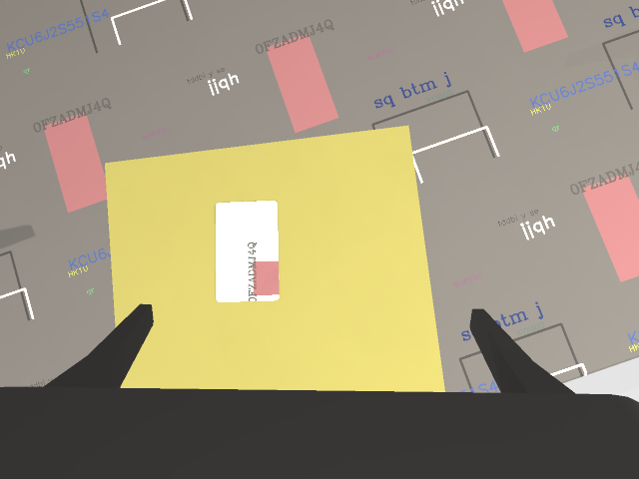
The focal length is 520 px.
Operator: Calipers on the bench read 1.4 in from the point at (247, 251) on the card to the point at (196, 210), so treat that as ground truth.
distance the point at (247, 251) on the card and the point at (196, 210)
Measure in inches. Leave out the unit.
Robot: 1.4
